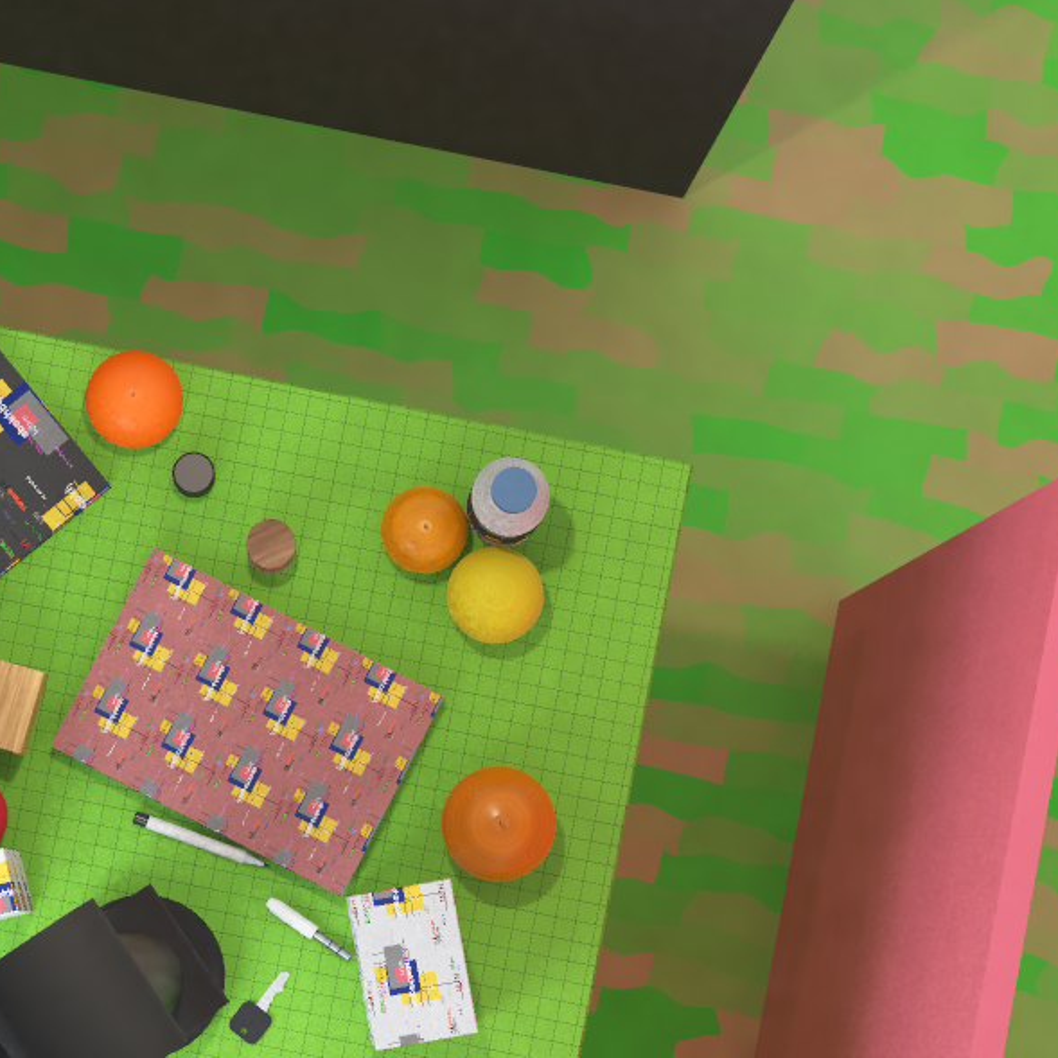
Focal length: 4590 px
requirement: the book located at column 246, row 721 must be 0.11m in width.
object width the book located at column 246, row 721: 0.15m
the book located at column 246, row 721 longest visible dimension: 0.22m
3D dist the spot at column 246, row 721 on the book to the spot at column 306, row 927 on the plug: 0.15m
